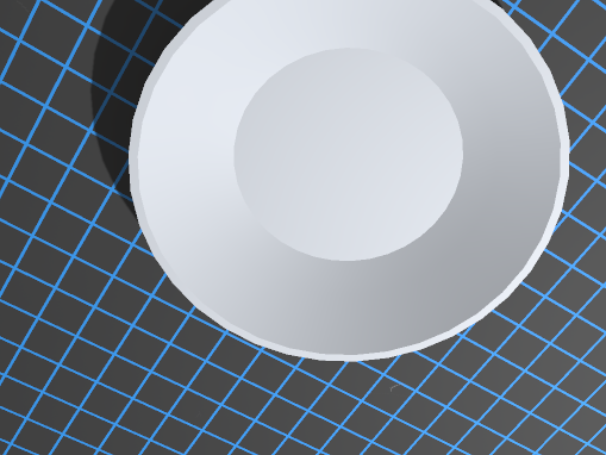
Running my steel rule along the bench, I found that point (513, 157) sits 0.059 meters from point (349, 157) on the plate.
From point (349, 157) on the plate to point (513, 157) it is 0.059 meters.
